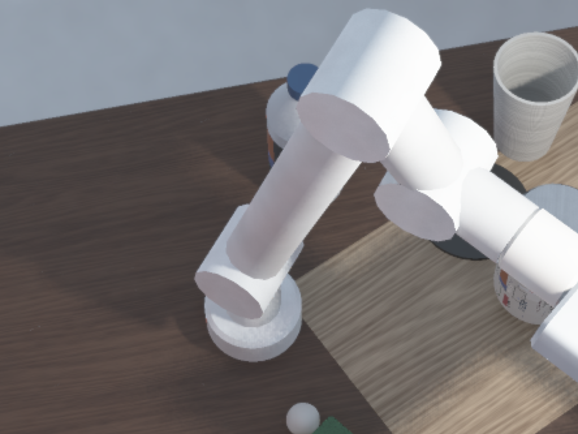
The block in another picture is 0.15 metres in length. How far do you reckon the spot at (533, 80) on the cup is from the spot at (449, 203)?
0.371 metres
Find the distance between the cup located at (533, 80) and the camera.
1.348 metres
